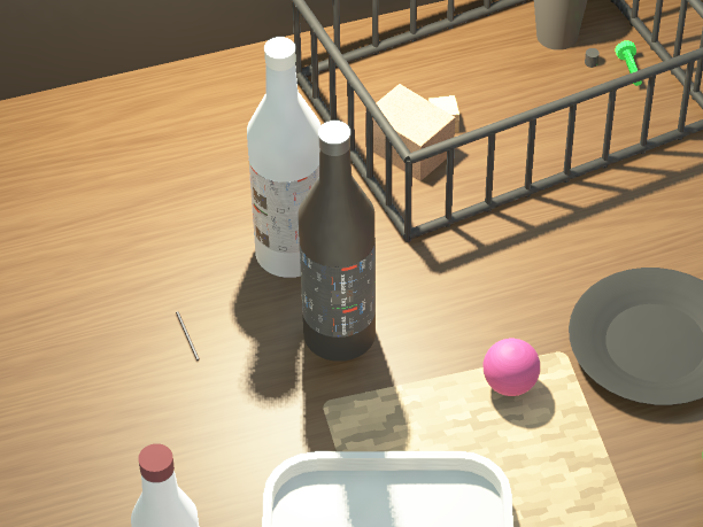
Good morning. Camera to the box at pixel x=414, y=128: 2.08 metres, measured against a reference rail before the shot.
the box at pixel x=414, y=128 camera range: 2.08 metres
